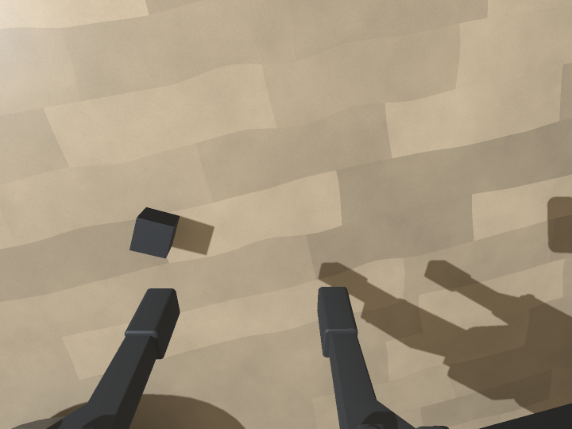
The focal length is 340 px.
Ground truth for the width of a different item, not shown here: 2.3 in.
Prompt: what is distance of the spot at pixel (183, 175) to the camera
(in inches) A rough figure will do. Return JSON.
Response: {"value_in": 8}

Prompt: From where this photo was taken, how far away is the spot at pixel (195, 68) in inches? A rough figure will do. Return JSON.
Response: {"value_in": 7}

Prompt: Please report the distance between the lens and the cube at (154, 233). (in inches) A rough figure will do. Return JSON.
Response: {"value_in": 7}

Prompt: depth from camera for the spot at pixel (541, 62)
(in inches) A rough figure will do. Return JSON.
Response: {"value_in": 8}

